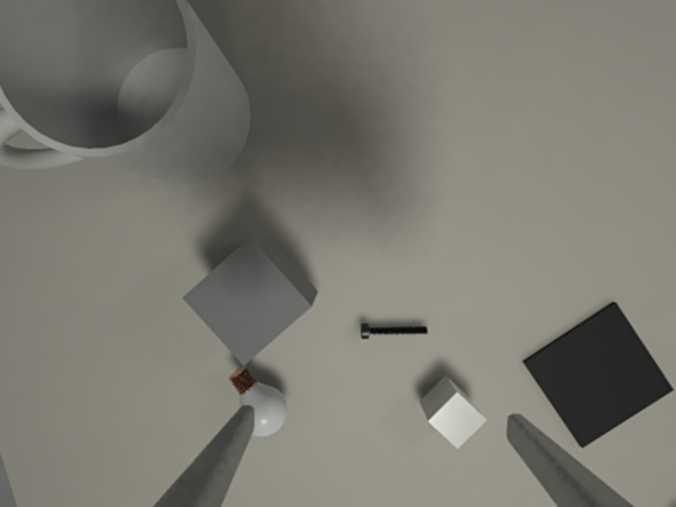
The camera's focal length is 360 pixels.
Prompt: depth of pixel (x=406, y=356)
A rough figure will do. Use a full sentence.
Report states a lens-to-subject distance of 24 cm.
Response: Relative to the camera, pixel (x=406, y=356) sits at a depth of 24 cm.

